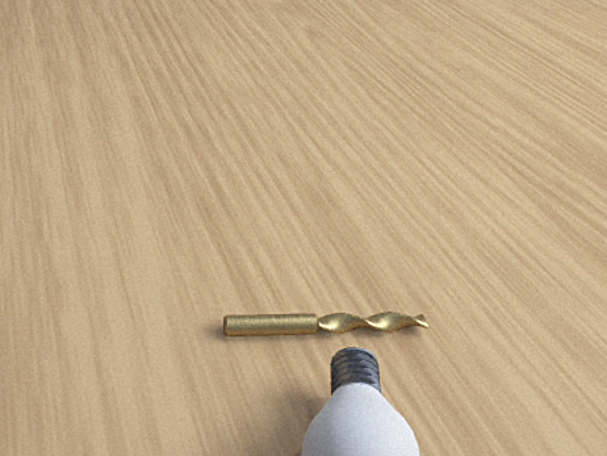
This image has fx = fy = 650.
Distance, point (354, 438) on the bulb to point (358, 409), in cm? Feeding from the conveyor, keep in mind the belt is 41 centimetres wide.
0.8
